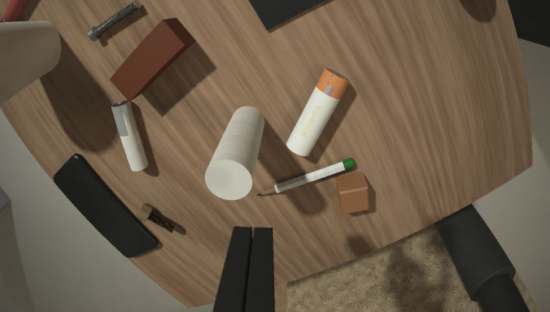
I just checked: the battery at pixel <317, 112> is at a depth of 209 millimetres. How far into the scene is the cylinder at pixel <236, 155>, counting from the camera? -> Depth: 159 millimetres.
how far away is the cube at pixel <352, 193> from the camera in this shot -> That's 237 millimetres.
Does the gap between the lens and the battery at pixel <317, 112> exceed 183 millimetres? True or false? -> True
